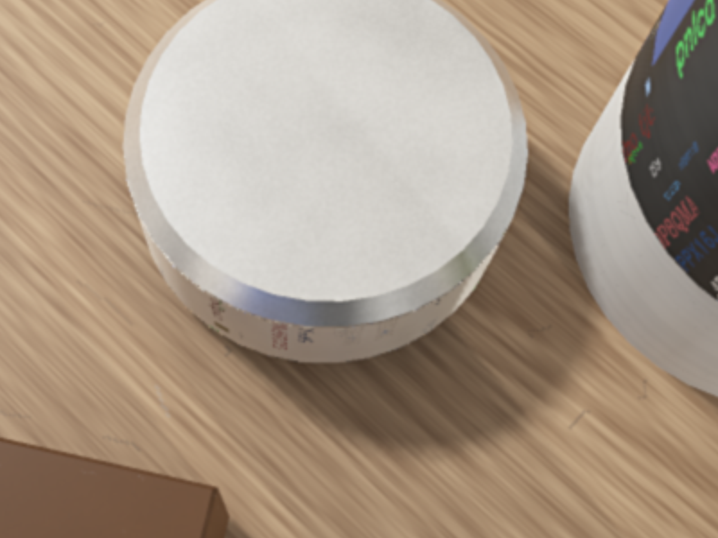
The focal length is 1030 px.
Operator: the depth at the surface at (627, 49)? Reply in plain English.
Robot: I'd say 266 millimetres.
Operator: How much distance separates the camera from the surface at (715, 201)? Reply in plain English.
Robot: Close to 181 millimetres.
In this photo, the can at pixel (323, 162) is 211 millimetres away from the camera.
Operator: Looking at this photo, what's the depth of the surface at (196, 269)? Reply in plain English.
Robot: 203 millimetres from the camera.
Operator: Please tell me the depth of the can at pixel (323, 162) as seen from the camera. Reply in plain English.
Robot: The camera is 211 millimetres from the can at pixel (323, 162).
